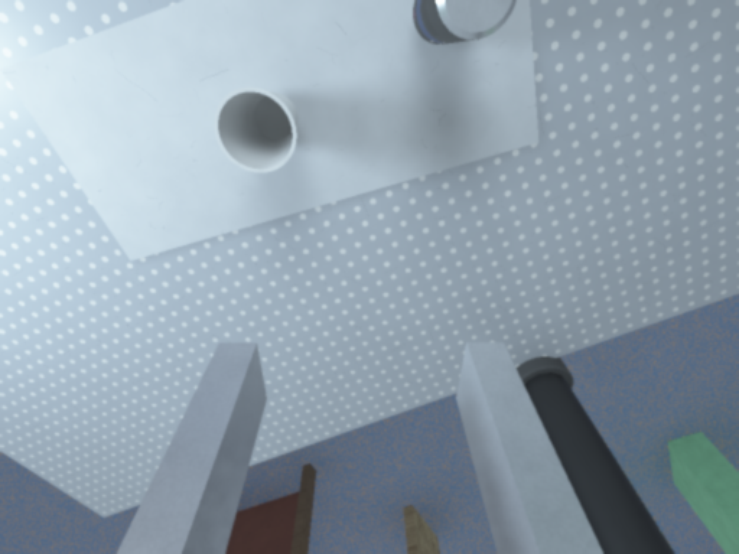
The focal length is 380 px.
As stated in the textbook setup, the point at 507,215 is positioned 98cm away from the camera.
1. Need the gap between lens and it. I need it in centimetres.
98cm
